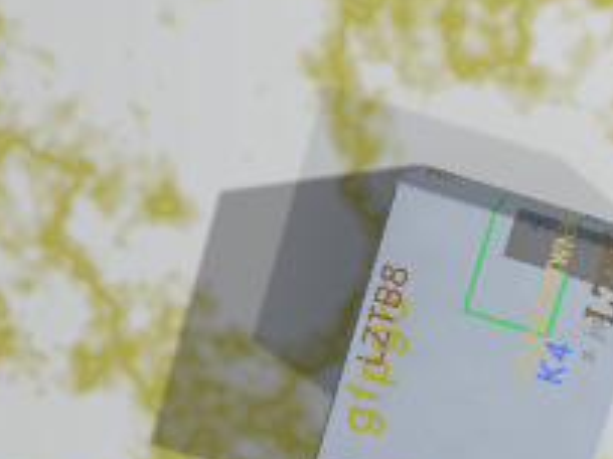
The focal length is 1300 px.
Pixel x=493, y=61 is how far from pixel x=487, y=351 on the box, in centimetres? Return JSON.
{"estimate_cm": 8.6}
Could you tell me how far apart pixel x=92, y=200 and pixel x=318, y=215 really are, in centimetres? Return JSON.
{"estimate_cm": 6.5}
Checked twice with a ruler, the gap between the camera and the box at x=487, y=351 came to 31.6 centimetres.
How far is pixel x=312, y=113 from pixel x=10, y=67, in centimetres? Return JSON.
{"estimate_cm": 8.7}
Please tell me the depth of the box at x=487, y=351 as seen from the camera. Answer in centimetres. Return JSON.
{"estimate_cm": 31.6}
